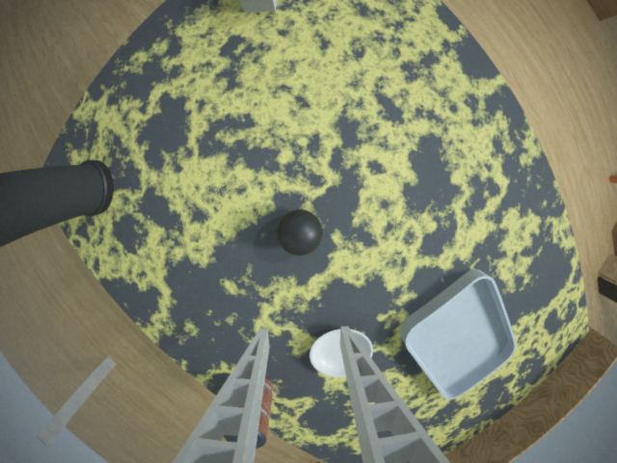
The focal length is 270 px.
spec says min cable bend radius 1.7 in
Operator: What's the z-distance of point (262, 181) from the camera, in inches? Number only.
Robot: 13.6
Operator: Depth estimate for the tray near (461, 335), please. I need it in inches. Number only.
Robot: 15.7
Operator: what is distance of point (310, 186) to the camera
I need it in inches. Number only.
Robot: 13.6
